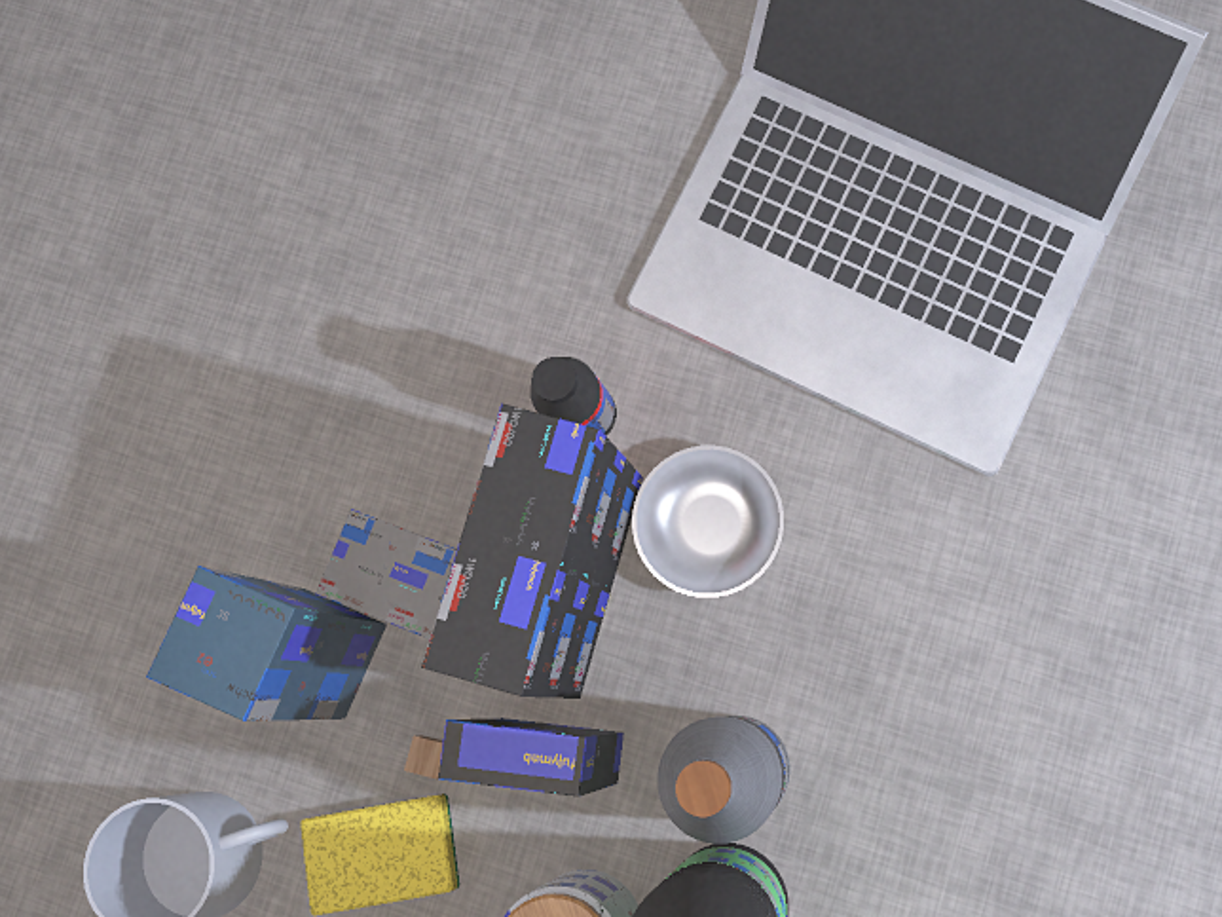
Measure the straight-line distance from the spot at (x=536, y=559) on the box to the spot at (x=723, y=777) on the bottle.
7in
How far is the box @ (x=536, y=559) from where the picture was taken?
41in
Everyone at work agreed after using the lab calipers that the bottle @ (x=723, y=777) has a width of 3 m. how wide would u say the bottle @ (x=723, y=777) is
3 m can't be right. It looks like about 3in.
